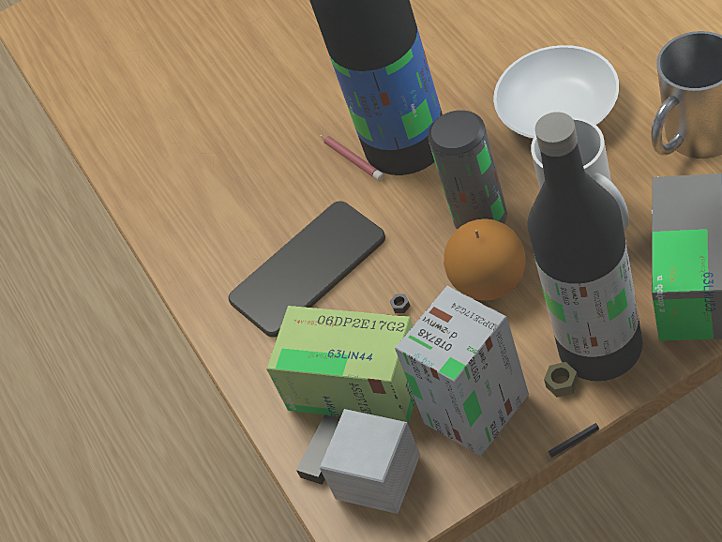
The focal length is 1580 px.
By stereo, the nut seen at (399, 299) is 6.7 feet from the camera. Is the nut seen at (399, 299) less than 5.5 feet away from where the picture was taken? No
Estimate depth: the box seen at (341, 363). About 6.2 feet
